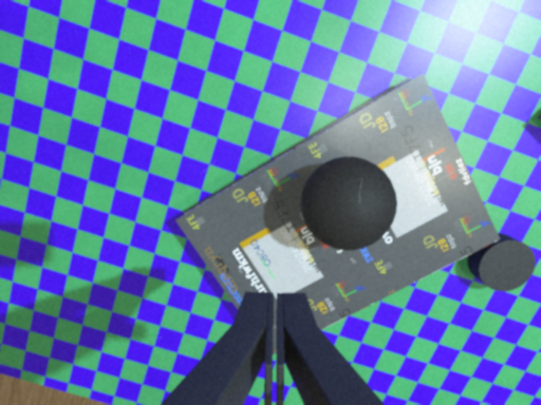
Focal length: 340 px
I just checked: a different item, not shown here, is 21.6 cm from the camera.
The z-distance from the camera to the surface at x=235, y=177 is 25.7 cm.
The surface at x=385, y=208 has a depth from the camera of 18.6 cm.
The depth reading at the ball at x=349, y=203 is 18.2 cm.
